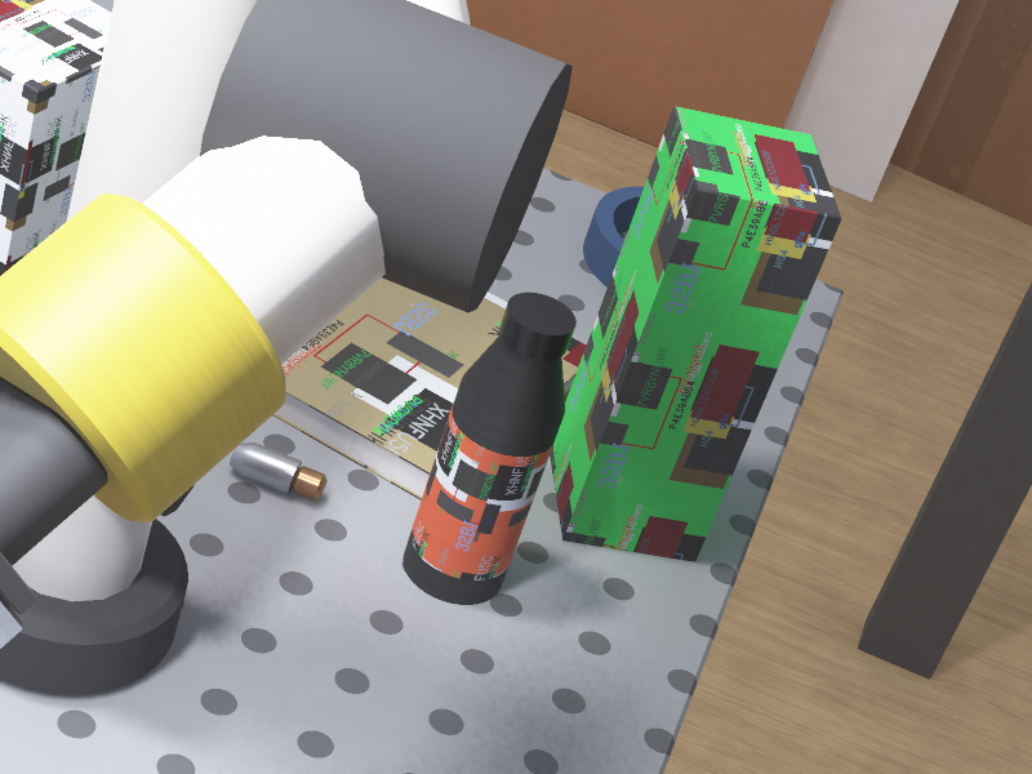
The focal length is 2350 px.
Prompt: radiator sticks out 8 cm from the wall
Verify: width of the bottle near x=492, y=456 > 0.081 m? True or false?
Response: False

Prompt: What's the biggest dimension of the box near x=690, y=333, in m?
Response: 0.21

